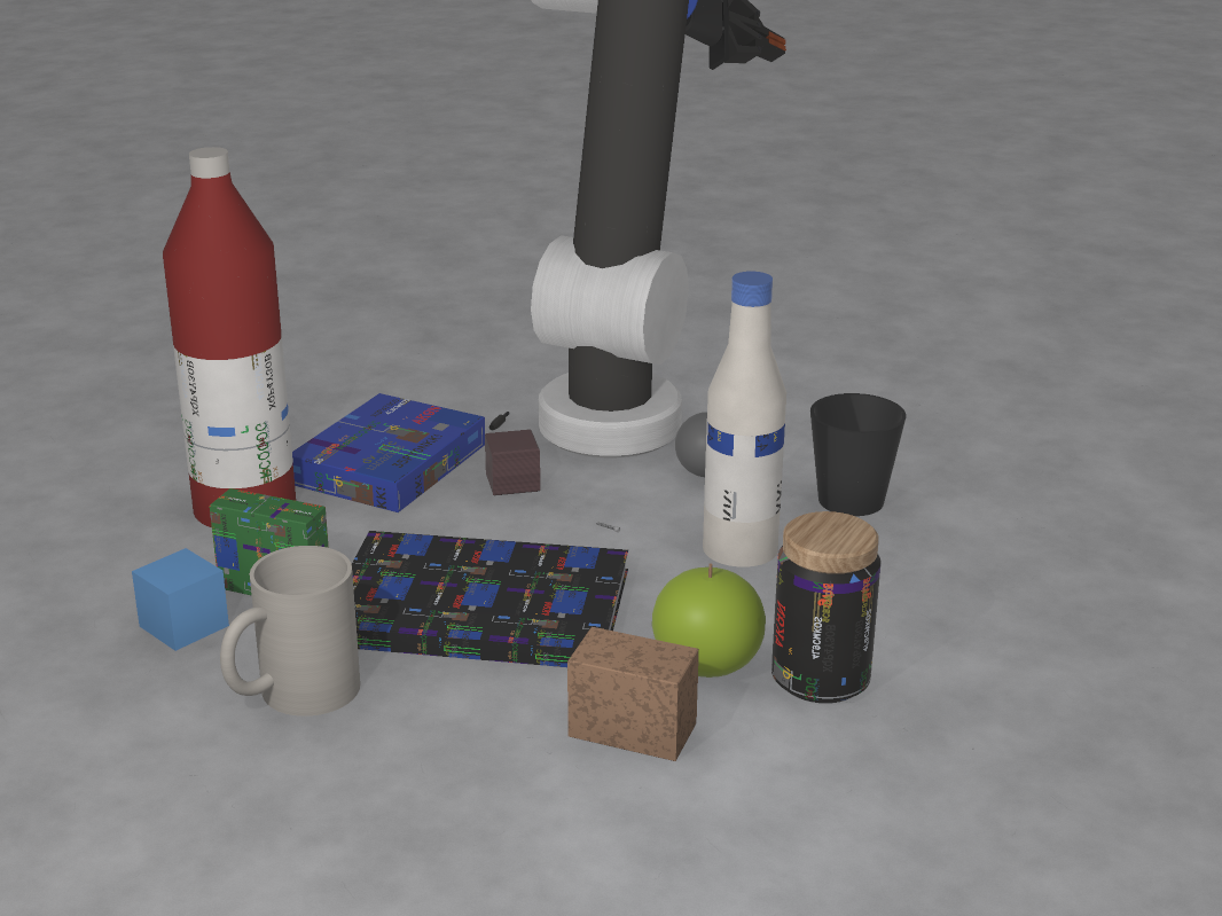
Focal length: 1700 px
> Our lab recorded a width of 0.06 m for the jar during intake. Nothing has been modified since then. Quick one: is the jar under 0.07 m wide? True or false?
true
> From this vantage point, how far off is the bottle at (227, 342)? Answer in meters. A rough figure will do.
about 1.19 m
